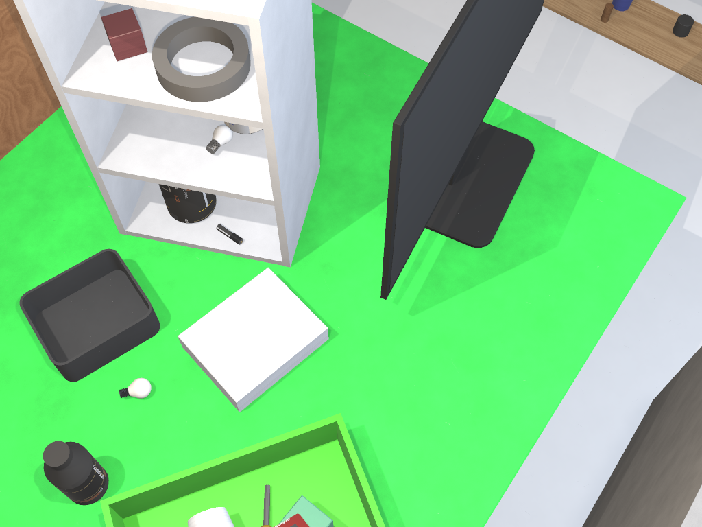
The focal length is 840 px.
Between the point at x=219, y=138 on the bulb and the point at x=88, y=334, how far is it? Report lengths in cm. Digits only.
33.1
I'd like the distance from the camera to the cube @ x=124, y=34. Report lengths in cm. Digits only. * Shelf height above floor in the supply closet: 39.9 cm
95.1
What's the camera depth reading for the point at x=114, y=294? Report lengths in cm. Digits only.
119.4
